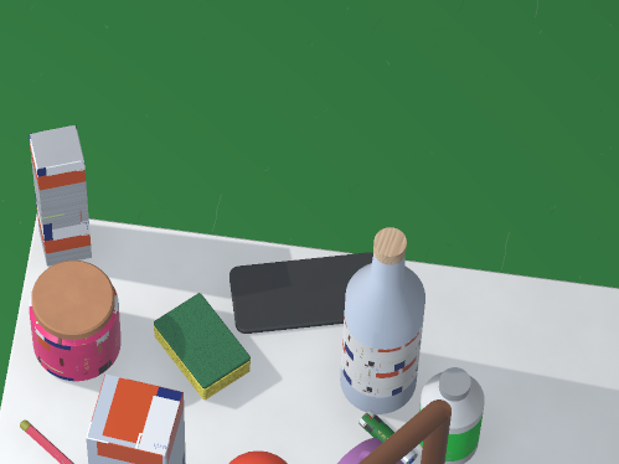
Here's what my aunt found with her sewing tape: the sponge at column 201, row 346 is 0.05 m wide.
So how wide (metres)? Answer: Measured across, the sponge at column 201, row 346 comes to 0.05 m.
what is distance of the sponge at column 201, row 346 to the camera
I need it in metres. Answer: The sponge at column 201, row 346 is at a depth of 2.85 m.
